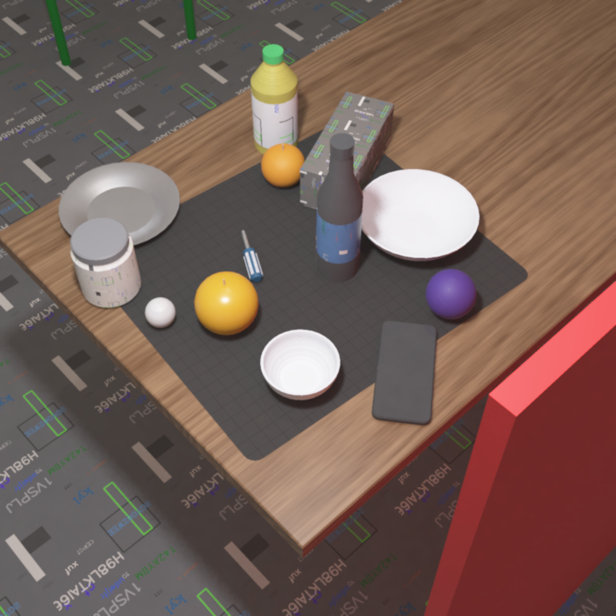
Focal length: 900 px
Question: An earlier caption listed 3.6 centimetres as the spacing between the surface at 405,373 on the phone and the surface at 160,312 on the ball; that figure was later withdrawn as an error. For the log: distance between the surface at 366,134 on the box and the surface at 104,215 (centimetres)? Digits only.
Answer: 40.5

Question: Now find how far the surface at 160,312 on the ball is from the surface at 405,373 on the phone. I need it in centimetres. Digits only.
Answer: 32.6

